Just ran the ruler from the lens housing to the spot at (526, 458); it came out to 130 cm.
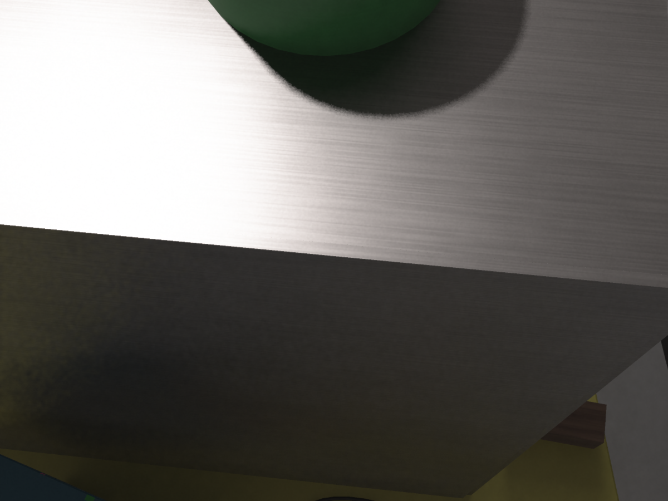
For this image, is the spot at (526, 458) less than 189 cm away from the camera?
yes
